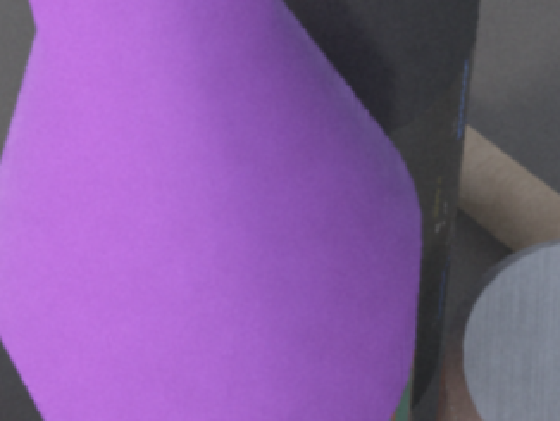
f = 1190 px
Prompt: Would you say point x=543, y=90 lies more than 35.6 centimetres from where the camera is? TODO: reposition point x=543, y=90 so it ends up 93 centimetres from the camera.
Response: yes

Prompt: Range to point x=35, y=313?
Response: Roughly 18.4 centimetres.

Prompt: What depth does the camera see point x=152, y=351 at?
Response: 17.7 centimetres or so.

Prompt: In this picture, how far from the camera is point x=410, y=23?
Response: It's 23.2 centimetres away.

